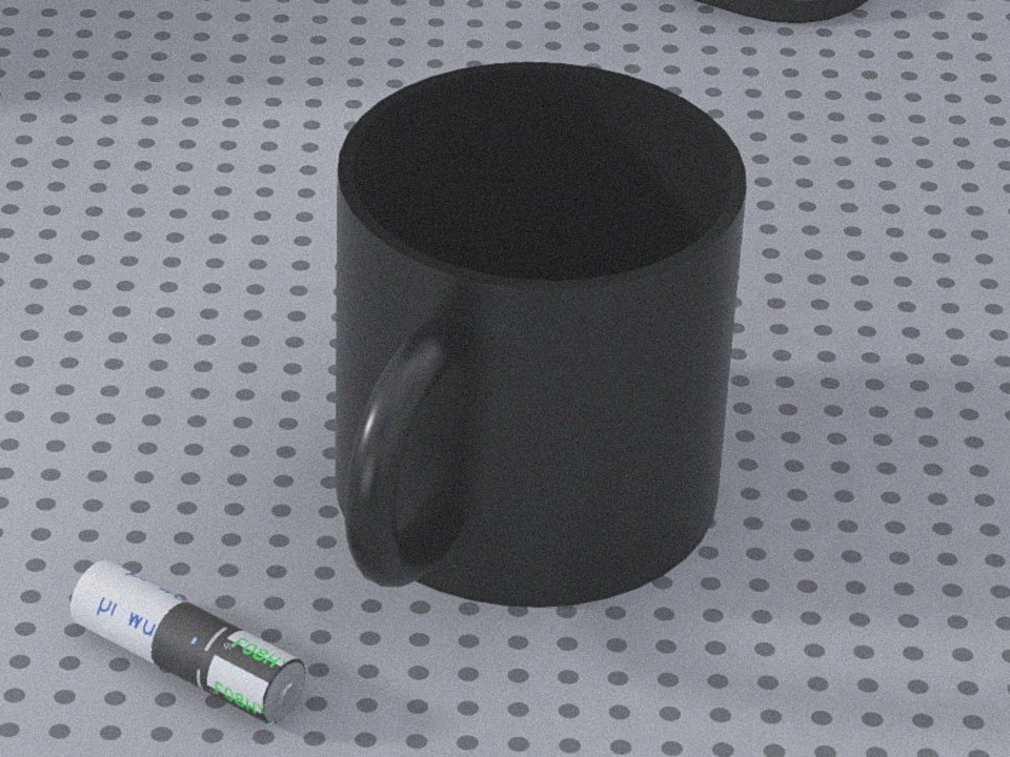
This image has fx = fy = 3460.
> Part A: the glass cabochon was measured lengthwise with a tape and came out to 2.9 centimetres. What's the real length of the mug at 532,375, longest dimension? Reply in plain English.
That's around 11.5 centimetres.
